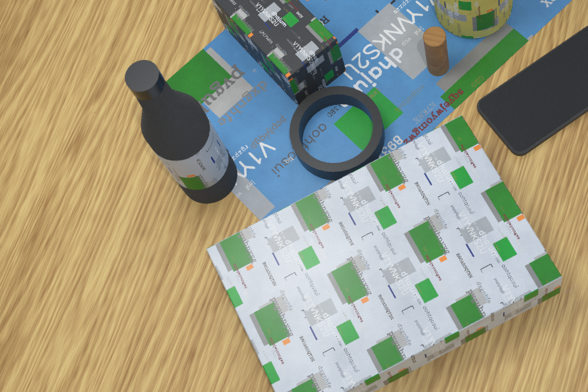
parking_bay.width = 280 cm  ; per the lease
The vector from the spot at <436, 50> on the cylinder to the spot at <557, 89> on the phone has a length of 13 cm.
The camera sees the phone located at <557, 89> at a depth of 112.7 cm.
